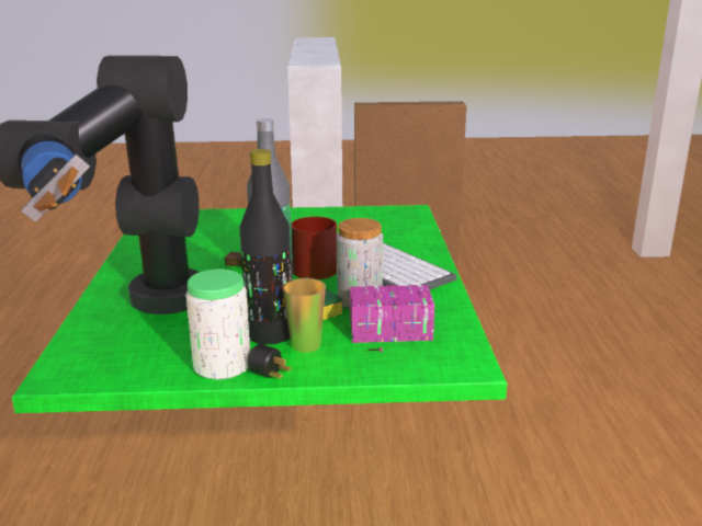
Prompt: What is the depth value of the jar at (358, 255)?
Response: The camera is 1.221 meters from the jar at (358, 255).

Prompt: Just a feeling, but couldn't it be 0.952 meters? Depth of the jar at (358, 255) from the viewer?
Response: The camera is 1.221 meters from the jar at (358, 255).

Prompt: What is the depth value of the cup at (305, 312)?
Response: 1.104 meters from the camera.

